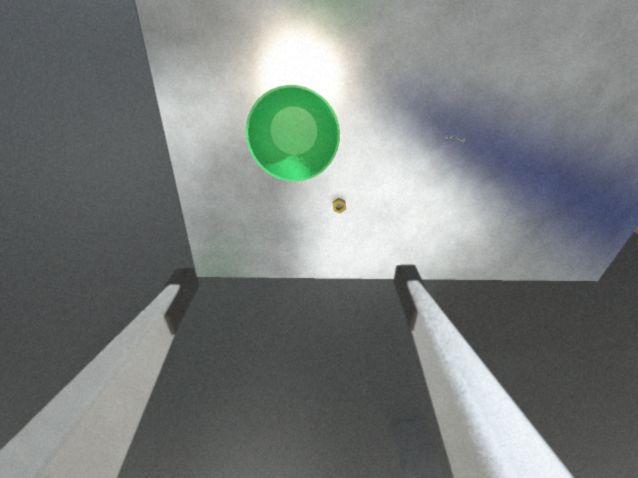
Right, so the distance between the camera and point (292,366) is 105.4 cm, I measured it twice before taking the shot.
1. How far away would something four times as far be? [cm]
421.6 cm
